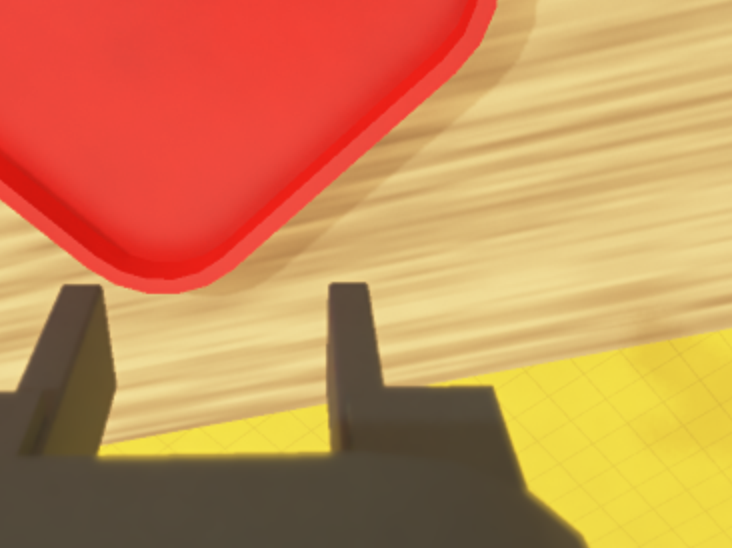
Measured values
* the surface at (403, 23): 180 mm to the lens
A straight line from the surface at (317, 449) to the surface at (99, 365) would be 166 mm long.
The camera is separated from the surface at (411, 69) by 185 mm.
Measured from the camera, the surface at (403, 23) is 180 mm away.
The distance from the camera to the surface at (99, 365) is 86 mm.
